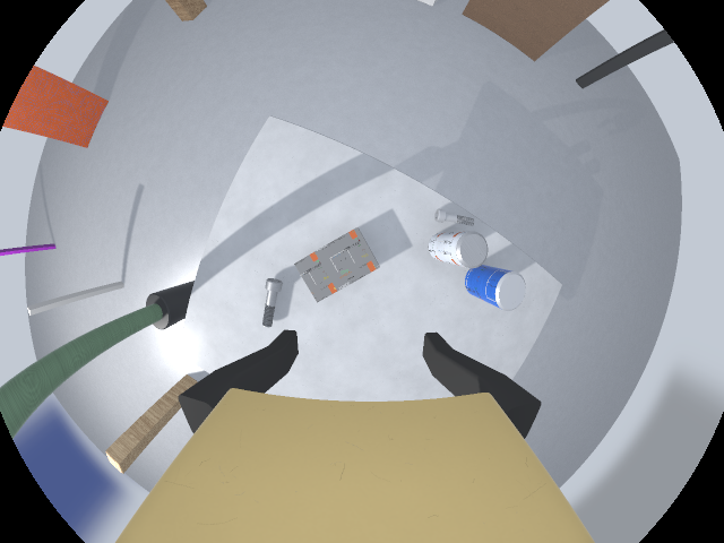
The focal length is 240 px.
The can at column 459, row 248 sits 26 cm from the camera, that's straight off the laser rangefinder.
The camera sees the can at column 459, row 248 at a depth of 26 cm.
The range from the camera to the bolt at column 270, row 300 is 35 cm.
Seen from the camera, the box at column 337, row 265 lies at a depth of 33.6 cm.
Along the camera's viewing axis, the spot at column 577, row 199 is 95.3 cm out.
